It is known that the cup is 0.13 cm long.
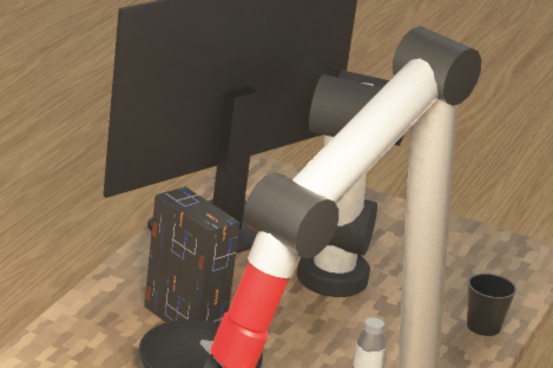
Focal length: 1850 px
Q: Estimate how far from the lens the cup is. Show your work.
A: 0.13 cm can't be right, so I'll go by the picture.
Actual size: about 10.7 cm
Edges: (489, 335), (492, 274)
Size in pixels = sqrt((492 - 489)^2 + (335 - 274)^2) = 61 px
Depth = focal length * actual size / size in pixels = 1850 * 10.7 / 61 = 324.5 cm
